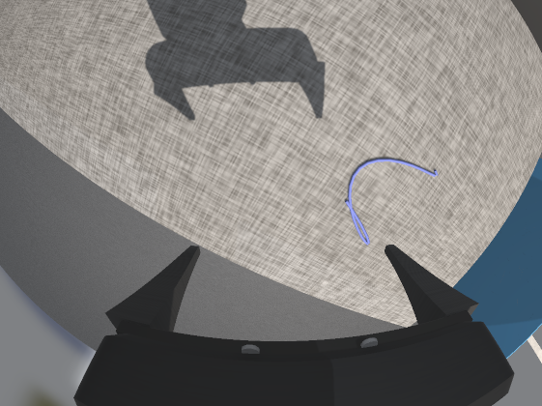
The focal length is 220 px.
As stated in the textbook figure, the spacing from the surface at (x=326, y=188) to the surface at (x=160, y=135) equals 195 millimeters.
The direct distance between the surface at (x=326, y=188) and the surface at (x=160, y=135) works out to 195 millimeters.
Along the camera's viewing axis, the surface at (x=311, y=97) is 204 millimeters out.
